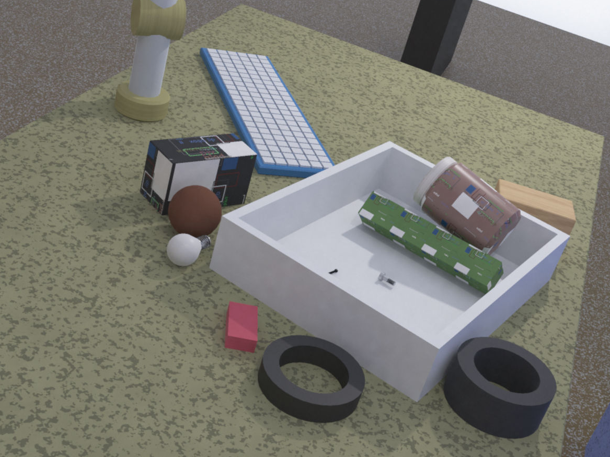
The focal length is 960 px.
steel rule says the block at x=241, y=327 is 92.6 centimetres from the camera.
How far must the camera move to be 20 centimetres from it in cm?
72.6 centimetres.

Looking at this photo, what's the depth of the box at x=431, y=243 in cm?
112.3 centimetres.

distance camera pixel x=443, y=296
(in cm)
109.4 centimetres.

